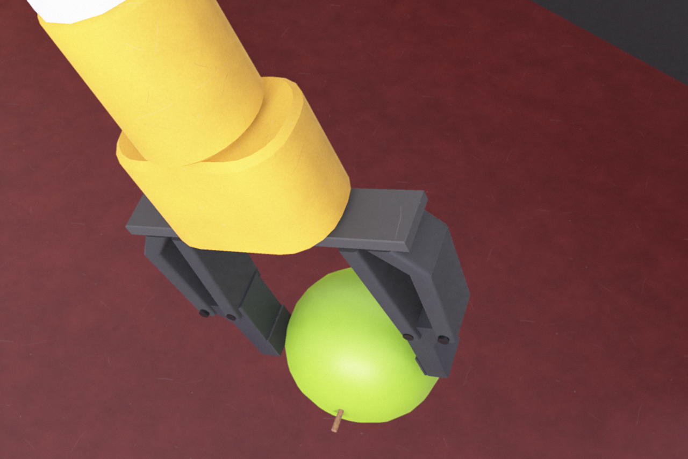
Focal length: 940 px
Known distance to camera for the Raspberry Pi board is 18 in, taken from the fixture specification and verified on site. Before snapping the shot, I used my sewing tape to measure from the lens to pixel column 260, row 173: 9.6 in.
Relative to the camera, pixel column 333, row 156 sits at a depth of 10.5 in.
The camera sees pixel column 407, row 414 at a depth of 47.8 in.
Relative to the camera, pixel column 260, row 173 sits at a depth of 9.6 in.
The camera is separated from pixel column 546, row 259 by 55.4 in.
